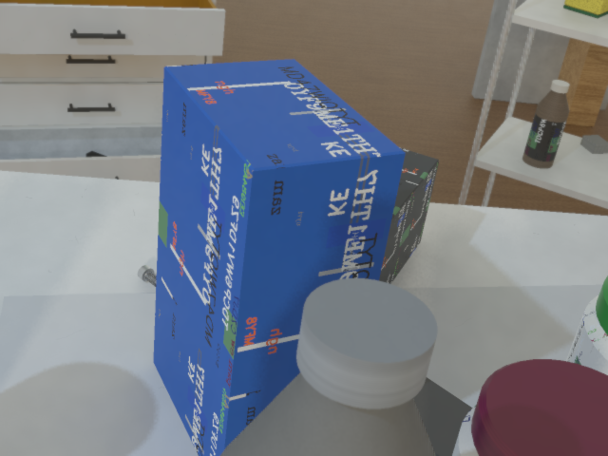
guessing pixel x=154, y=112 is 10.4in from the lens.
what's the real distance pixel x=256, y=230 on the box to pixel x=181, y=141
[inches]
2.8
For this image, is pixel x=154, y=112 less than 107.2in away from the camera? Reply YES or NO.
YES
